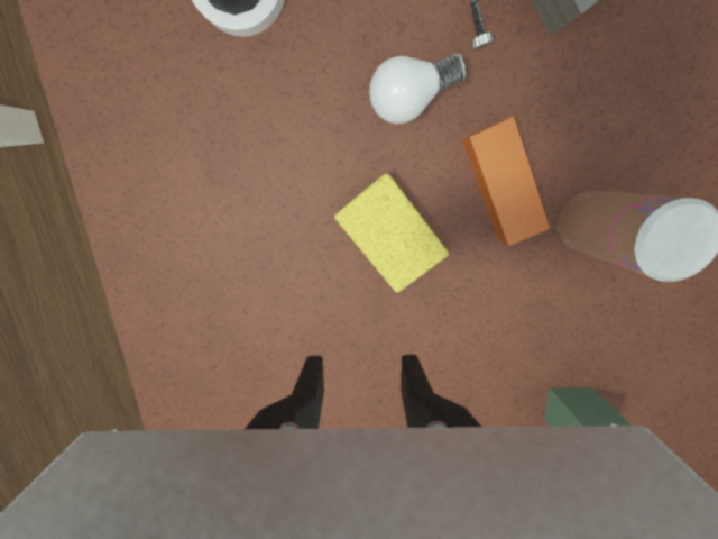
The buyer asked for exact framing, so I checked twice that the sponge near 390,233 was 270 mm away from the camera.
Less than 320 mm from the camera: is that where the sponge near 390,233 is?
Yes

